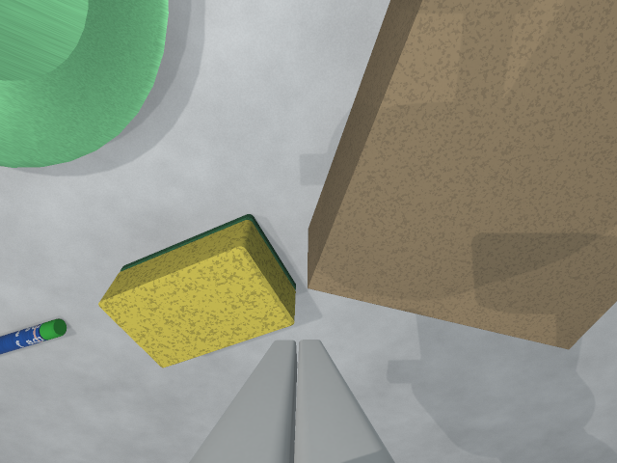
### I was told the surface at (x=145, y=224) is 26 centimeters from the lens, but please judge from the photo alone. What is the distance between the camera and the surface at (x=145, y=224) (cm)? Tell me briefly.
23.9 centimetres or so.

